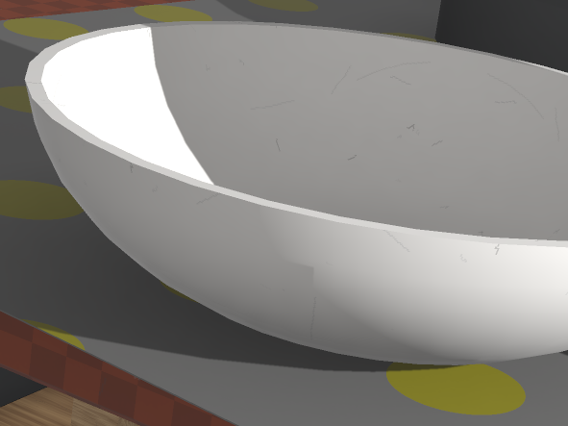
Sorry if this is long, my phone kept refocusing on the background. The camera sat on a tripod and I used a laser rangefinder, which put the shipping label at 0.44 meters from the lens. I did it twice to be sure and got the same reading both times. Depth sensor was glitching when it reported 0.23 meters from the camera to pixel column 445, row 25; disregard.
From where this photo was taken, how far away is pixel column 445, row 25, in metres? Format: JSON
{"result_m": 0.566}
